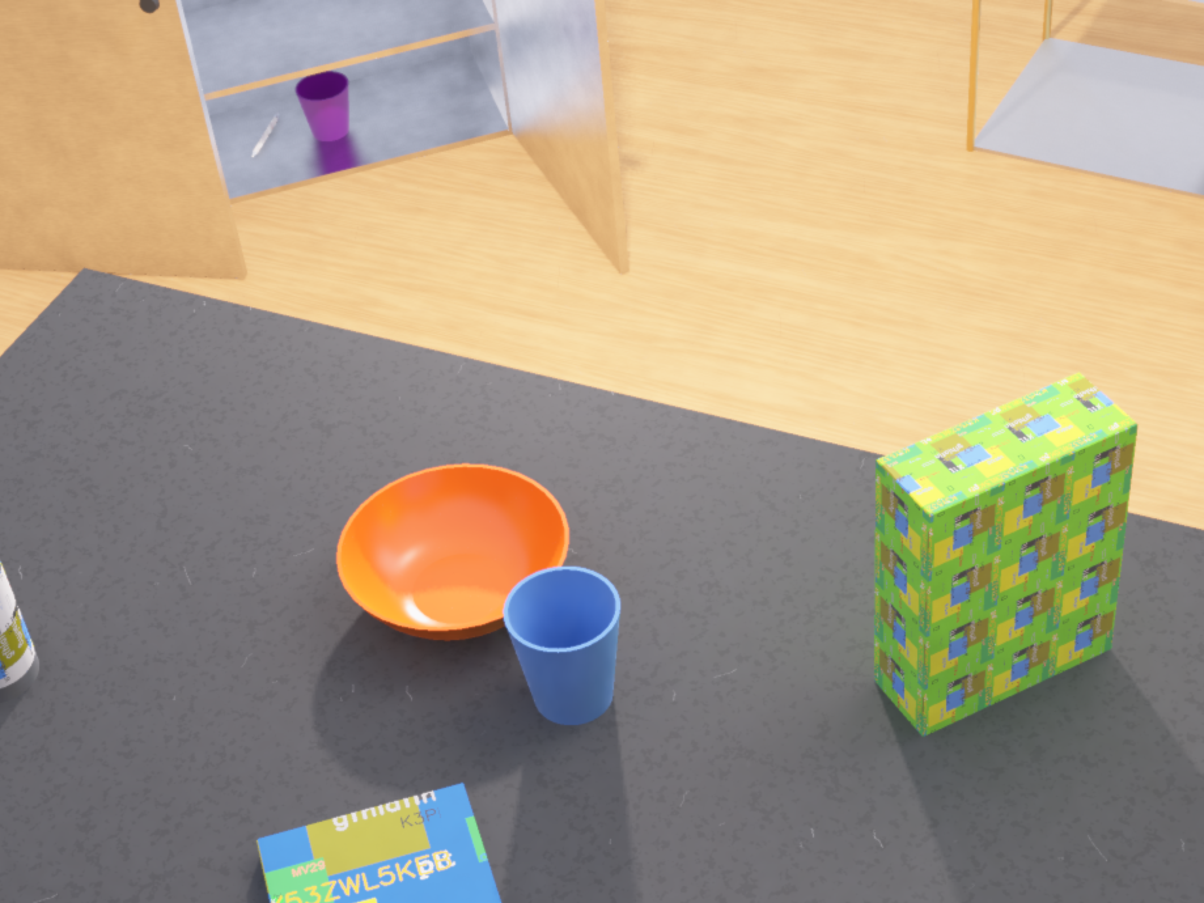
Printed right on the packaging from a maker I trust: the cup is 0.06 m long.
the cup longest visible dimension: 0.06 m
